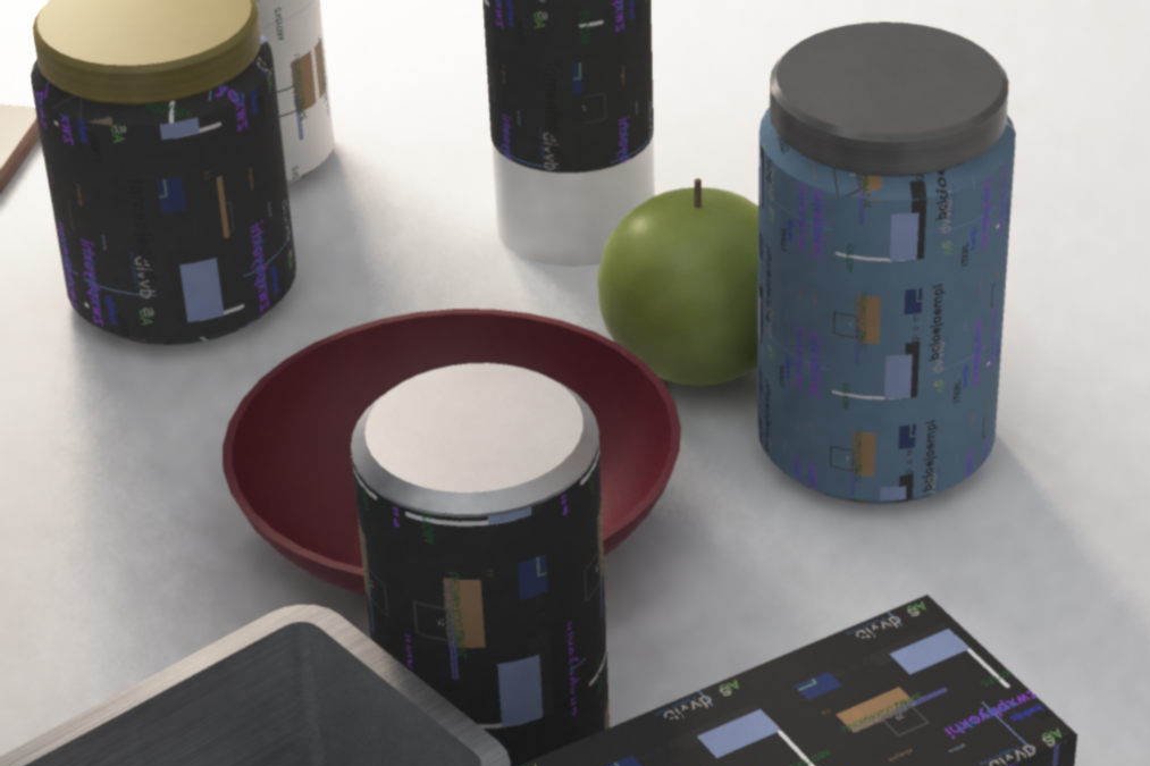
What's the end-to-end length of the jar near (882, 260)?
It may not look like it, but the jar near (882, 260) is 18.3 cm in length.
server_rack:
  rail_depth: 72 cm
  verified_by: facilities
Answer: 18.3 cm
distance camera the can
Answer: 86.6 cm
